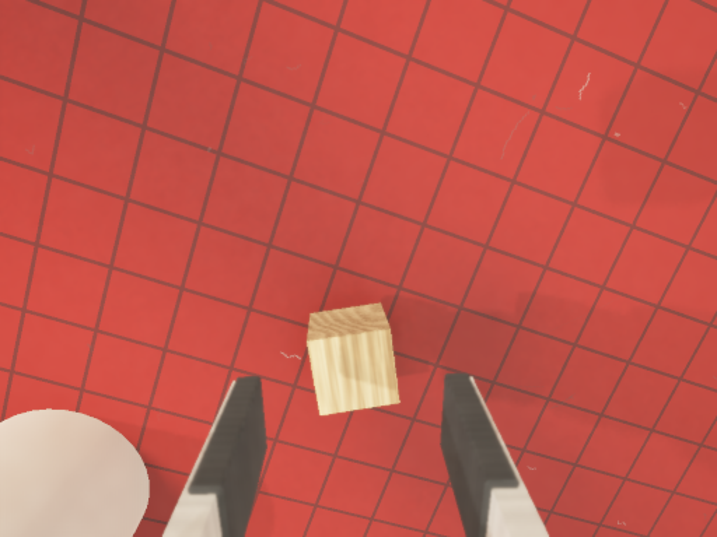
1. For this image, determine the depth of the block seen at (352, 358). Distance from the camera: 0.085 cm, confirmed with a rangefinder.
That 0.085 cm doesn't fit this picture. I'd estimate 17 cm.
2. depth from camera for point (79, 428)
approximately 19 cm
